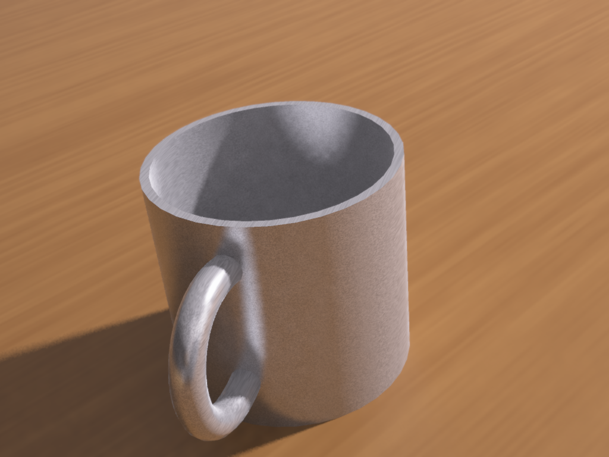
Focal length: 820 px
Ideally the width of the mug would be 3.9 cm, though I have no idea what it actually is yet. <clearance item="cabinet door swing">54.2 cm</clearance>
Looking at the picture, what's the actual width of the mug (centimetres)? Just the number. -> 7.8
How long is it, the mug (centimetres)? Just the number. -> 11.2
